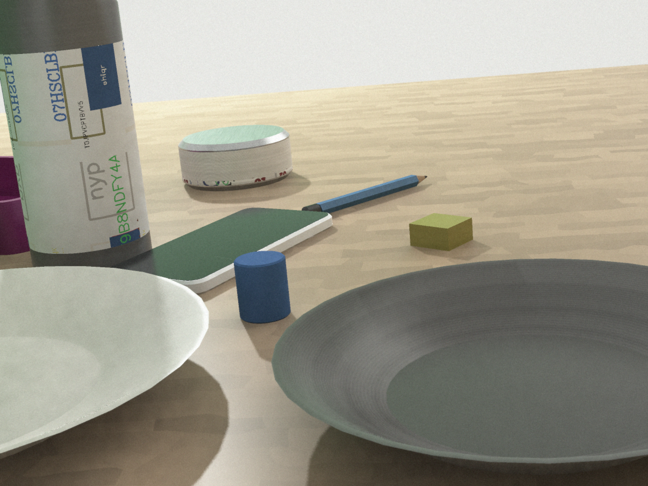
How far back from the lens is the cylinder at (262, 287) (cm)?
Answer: Approx. 47.2 cm
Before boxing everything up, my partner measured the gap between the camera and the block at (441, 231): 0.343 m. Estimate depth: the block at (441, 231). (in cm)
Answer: 34.3 cm
